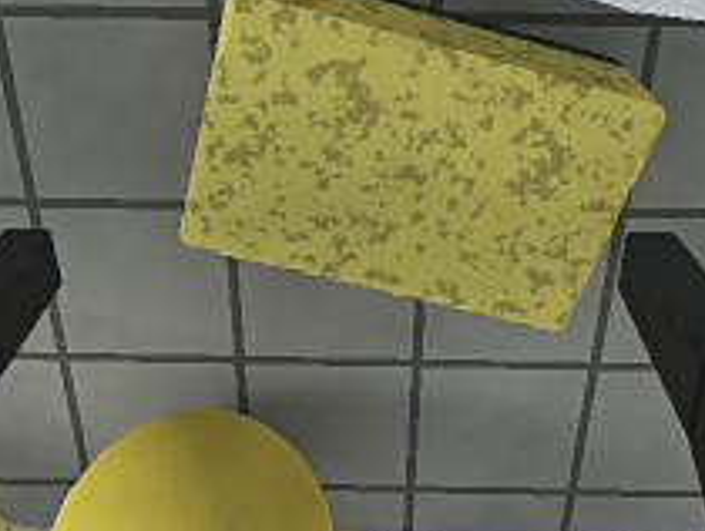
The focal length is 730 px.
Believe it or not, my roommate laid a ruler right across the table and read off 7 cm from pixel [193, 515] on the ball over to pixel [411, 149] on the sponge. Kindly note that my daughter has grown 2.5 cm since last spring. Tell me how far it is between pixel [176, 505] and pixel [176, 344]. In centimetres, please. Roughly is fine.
4 cm
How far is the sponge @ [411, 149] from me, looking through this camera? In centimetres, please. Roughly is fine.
10 cm
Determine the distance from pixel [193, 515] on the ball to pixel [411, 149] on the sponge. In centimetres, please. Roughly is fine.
7 cm
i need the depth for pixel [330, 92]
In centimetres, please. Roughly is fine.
10 cm
